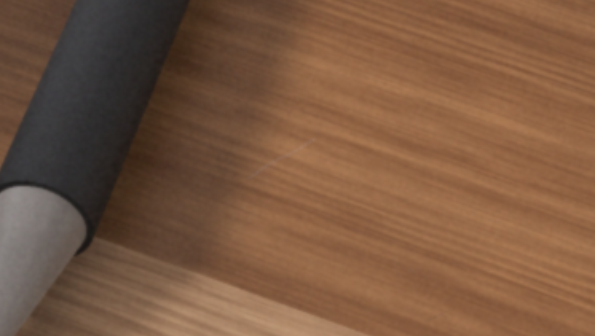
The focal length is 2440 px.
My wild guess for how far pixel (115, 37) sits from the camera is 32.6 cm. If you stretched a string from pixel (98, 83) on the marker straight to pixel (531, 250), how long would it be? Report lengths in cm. 7.2
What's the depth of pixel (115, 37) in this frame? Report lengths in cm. 38.8
